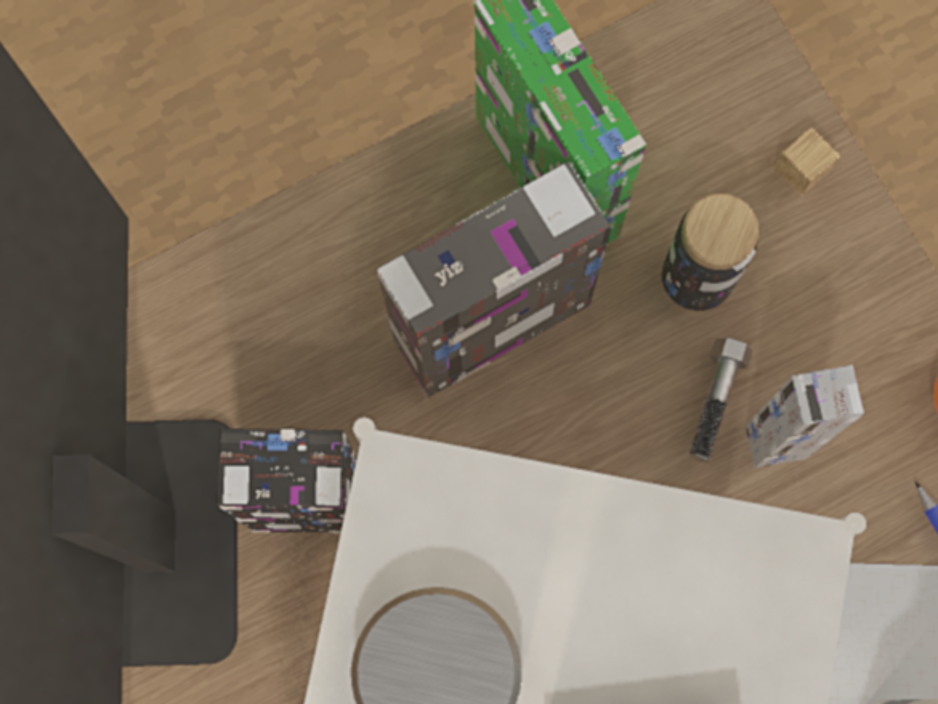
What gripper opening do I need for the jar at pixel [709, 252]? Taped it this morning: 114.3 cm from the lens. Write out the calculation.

Distance = 114.3 cm (from the question)
Edges: (675, 235), (743, 269)
Size in pixels = sqrt((743 - 675)^2 + (269 - 235)^2) = 76 px
Focal length ≈ 1370 px
Actual size = distance * size in pixels / focal length = 114.3 * 76 / 1370 = 6.3 cm
